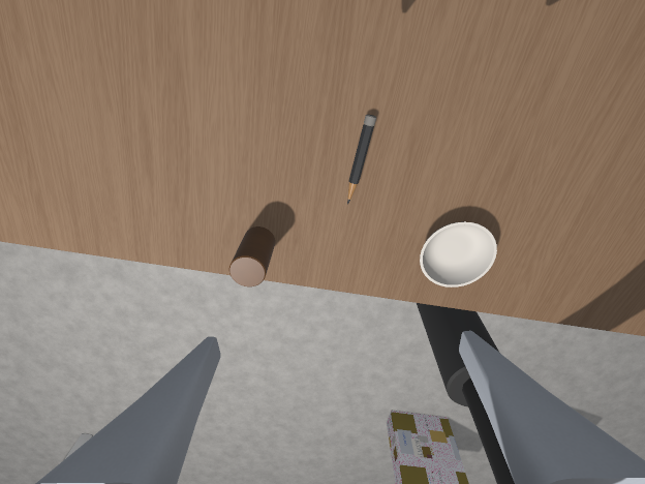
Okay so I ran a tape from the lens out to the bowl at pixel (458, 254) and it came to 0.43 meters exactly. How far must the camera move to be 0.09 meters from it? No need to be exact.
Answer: Going by the figure you gave, it's 0.34 meters.
